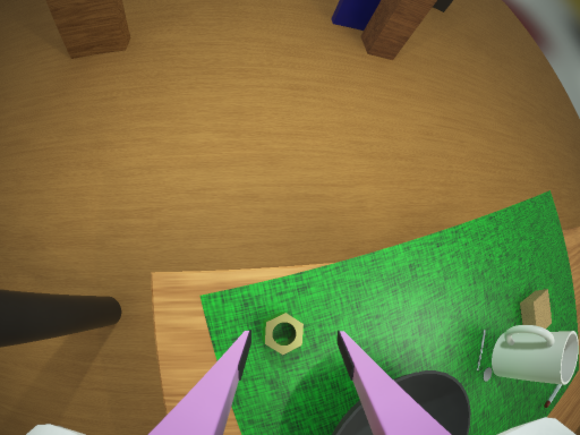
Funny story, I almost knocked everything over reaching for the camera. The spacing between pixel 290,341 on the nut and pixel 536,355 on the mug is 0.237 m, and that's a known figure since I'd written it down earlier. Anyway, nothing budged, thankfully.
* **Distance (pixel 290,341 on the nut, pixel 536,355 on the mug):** 0.237 m
